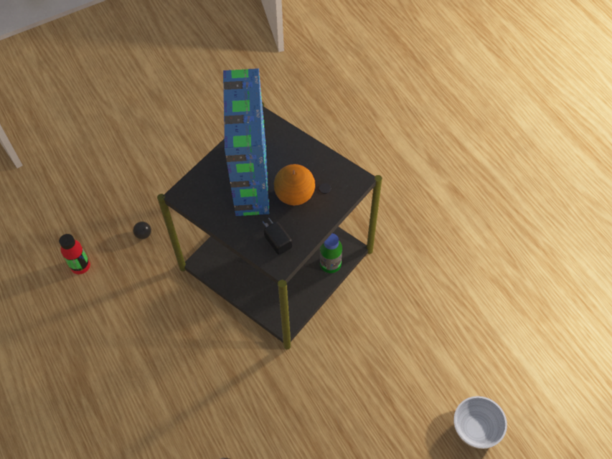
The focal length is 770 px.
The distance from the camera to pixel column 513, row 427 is 1.48 meters.
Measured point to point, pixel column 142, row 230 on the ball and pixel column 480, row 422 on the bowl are 0.81 meters apart.
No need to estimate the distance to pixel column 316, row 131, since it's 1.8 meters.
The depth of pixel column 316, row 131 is 1.8 meters.
